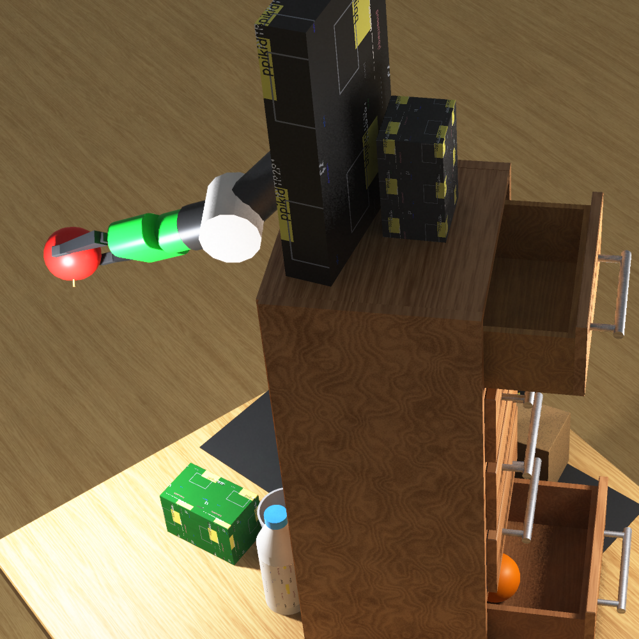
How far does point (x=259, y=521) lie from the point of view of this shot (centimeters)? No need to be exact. about 213 centimetres
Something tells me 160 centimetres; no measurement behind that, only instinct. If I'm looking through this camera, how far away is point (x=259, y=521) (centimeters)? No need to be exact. about 213 centimetres
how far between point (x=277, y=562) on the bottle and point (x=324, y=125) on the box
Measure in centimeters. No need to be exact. about 70 centimetres
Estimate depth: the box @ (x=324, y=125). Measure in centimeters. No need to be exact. about 155 centimetres
